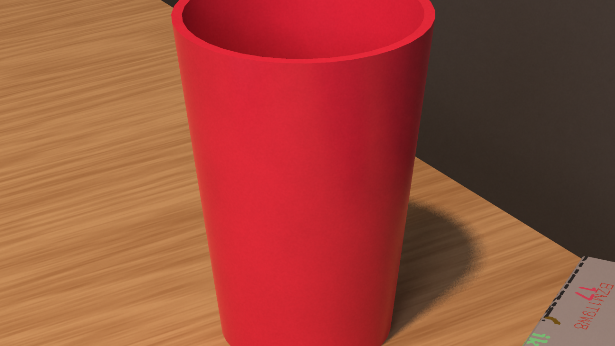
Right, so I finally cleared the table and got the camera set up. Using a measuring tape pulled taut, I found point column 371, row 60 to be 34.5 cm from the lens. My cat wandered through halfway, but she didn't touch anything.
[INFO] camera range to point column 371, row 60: 34.5 cm.
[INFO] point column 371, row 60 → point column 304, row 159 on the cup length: 2.5 cm.
